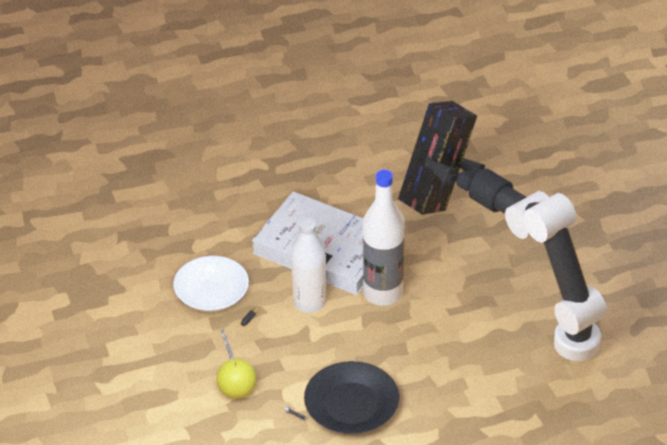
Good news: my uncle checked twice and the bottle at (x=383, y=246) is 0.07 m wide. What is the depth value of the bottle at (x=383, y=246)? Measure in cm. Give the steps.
Real size ≈ 7.0 cm, as given
Edges: (363, 237), (403, 237)
Apparent size = 403 − 363 = 40 px
Focal length ≈ 2070 px
Depth = focal length × real size ÷ apparent size = 2070 × 7.0 ÷ 40 = 362.2 cm
